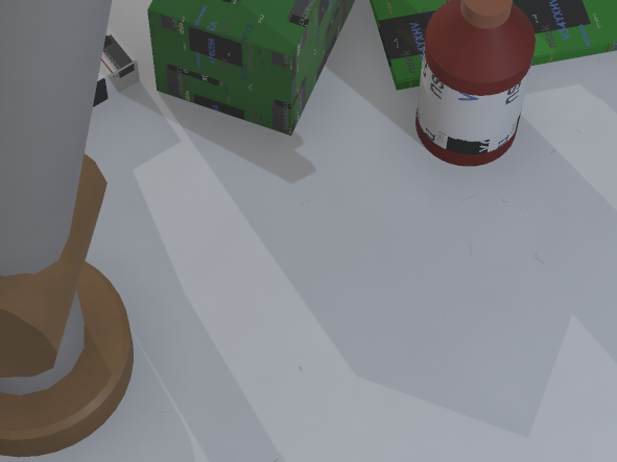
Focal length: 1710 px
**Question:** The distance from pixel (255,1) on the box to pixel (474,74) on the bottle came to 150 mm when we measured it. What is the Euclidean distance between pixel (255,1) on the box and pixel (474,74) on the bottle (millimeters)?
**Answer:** 150

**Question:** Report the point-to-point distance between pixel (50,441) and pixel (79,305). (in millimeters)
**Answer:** 84

